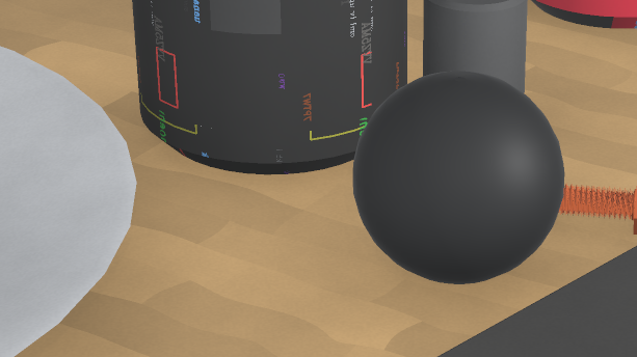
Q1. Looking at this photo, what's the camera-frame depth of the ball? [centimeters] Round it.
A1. 45 cm or so.

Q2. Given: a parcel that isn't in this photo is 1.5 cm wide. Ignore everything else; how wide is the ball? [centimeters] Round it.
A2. 5 cm wide.

